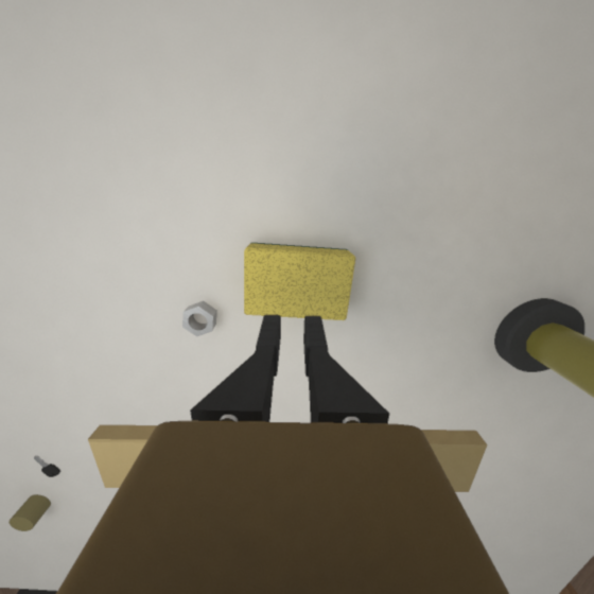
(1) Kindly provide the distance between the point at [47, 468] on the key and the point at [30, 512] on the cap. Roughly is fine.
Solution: A straight line from the point at [47, 468] on the key to the point at [30, 512] on the cap would be 3 inches long.
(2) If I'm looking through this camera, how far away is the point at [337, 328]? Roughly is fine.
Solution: The camera is separated from the point at [337, 328] by 12 inches.
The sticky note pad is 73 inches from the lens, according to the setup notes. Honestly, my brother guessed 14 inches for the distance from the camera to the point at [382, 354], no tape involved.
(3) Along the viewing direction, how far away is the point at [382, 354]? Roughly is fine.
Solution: The point at [382, 354] is at a depth of 13 inches.
